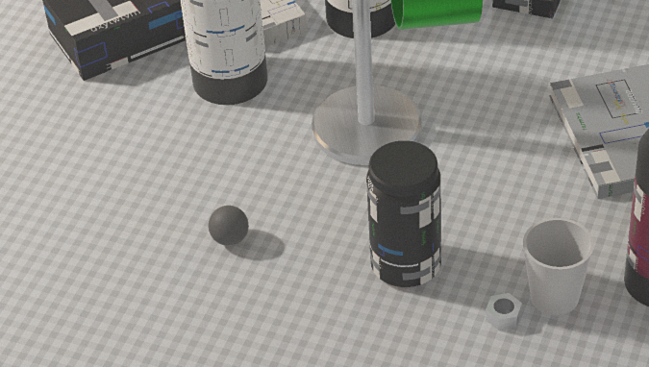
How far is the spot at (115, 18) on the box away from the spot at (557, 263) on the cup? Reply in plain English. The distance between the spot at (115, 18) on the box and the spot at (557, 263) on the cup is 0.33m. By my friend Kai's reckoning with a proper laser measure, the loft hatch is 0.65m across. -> According to the information above, 0.33m.
